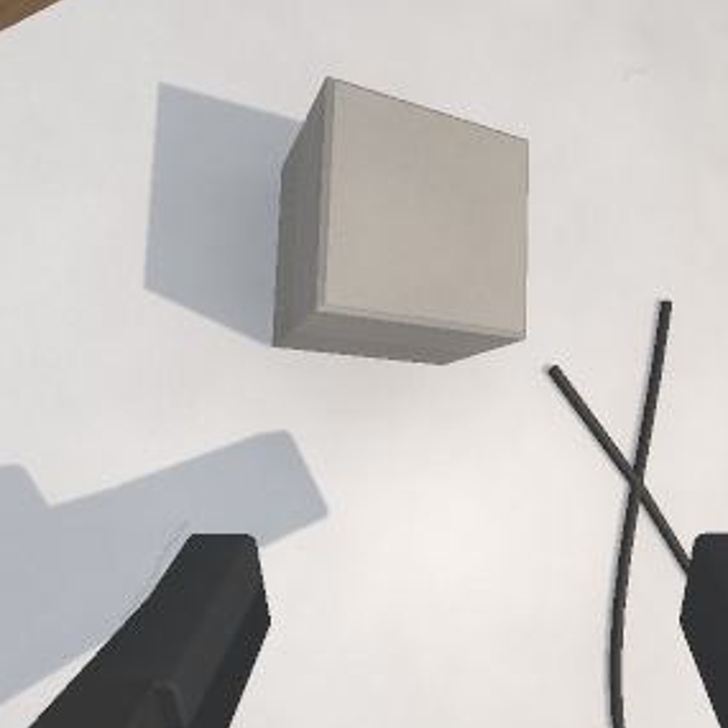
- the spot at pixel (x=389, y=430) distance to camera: 15.2 cm
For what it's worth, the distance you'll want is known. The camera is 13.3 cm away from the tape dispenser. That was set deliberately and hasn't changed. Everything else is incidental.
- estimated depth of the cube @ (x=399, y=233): 11.4 cm
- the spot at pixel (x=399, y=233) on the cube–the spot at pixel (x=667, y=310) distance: 10.9 cm
